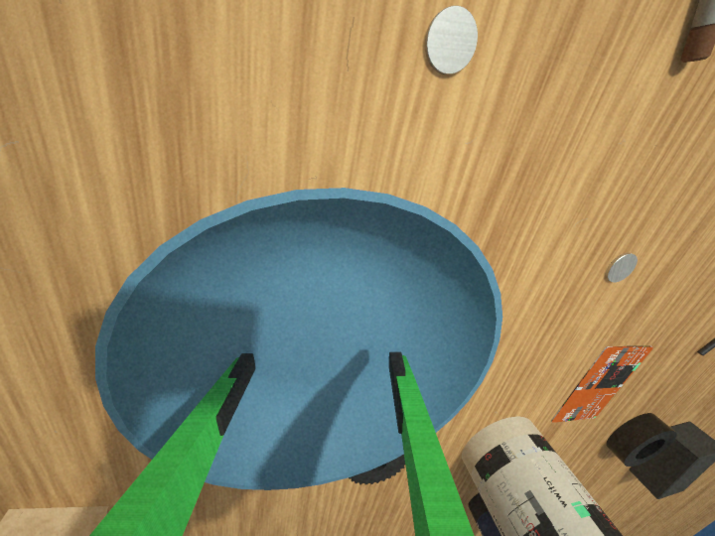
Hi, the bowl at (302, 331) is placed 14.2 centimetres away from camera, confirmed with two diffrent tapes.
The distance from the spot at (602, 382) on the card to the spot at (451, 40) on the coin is 27.9 centimetres.
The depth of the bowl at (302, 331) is 14.2 centimetres.
